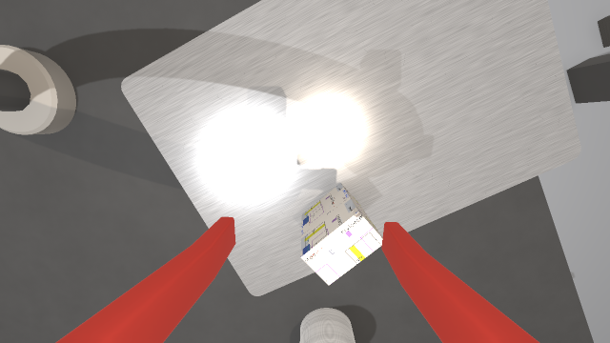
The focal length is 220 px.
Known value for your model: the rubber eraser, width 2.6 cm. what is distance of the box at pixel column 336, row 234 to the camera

around 18.6 cm

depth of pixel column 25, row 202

around 28 cm

